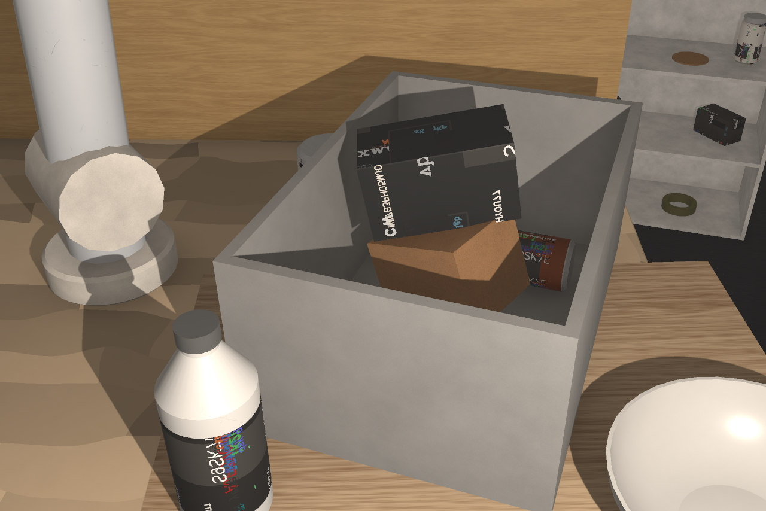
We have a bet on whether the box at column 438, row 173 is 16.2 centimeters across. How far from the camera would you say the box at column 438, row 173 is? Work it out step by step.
Actual size: about 13.0 cm
Endpoints: (361, 186), (515, 160)
Apparent size = sqrt((515 - 361)^2 + (186 - 160)^2) = 156 px
Focal length: about 830 px
Depth = focal length * actual size / apparent size = 830 * 13.0 / 156 = 69.2 cm
